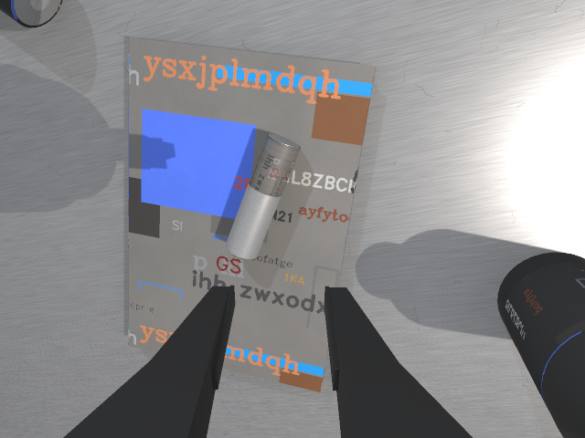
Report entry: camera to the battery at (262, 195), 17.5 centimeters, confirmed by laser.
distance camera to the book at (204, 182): 19.5 centimeters
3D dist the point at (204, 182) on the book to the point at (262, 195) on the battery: 3.5 centimeters
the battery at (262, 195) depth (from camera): 17.5 centimeters
